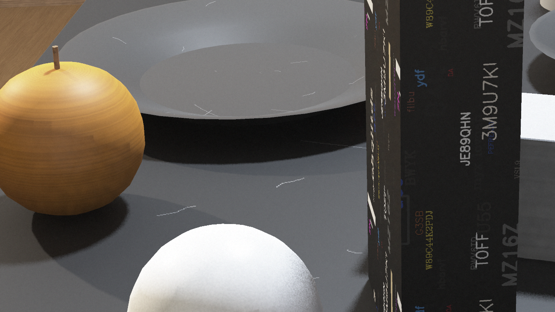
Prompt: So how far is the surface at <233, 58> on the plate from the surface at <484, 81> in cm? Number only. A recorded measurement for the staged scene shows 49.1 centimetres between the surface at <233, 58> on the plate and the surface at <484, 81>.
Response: 49.1

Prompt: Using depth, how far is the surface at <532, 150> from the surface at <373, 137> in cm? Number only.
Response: 9.7

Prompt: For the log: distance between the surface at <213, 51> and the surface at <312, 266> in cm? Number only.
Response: 34.4

